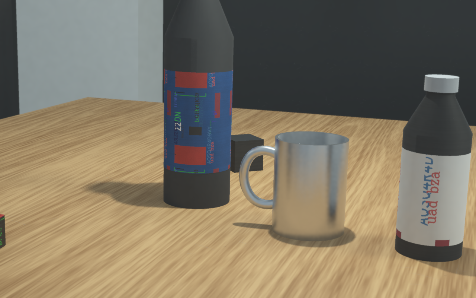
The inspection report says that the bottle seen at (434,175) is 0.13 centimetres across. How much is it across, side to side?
That 0.13 centimetres doesn't fit this picture. I'd estimate 6.1 centimetres.
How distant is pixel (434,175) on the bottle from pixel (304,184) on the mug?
around 12.4 centimetres
